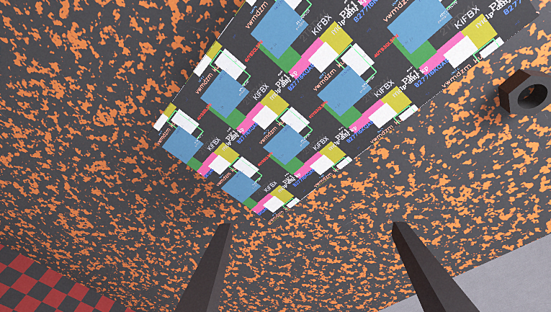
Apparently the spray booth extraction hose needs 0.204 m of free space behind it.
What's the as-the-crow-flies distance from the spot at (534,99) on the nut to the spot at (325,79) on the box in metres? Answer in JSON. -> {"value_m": 0.23}
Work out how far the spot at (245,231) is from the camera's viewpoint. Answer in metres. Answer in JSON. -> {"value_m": 0.455}
